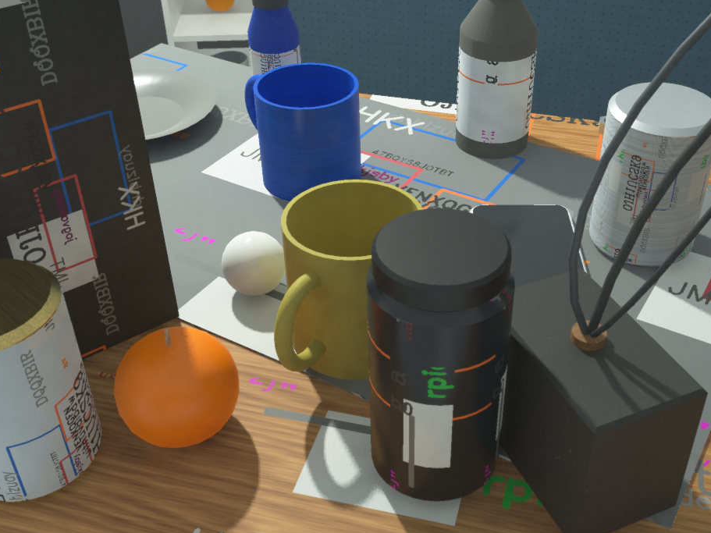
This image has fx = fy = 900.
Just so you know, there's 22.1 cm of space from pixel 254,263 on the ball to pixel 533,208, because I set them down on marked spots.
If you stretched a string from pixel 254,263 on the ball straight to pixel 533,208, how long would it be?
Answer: 22.1 cm.
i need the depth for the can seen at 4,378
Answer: 42.8 cm.
